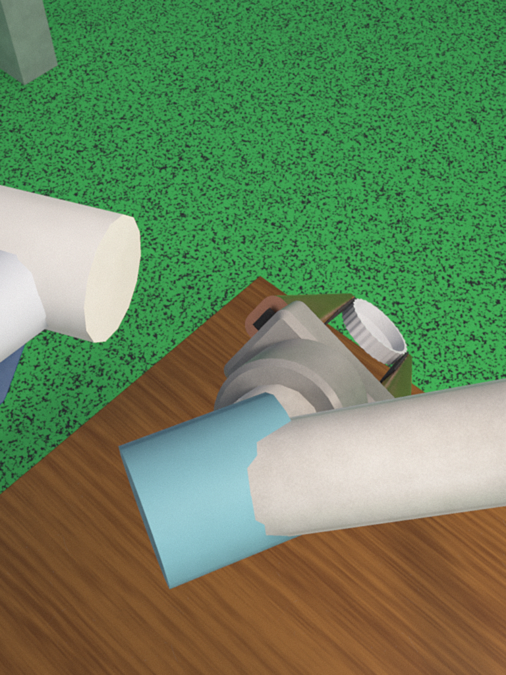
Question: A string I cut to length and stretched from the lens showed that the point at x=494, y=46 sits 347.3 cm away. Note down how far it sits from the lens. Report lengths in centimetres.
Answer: 347.3 cm

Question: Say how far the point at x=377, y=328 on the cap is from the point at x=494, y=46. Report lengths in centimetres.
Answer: 306.3 cm

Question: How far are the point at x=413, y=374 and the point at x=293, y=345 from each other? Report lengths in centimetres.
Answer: 207.5 cm

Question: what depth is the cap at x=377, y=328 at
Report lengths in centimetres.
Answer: 77.5 cm

